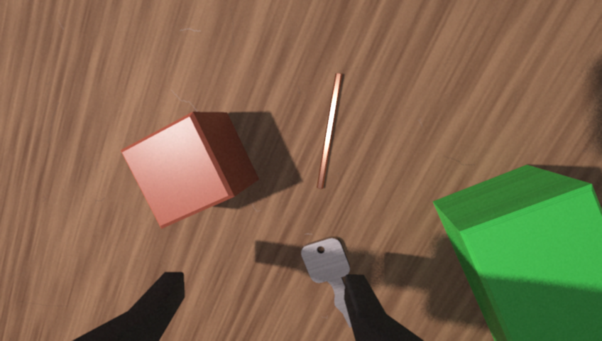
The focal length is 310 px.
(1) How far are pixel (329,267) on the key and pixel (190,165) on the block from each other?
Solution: ~3.3 inches.
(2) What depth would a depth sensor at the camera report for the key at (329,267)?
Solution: ~6.2 inches.
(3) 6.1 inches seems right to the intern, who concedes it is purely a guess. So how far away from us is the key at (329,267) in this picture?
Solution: ~6.2 inches.
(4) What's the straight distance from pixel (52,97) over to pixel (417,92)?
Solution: ~7.5 inches.
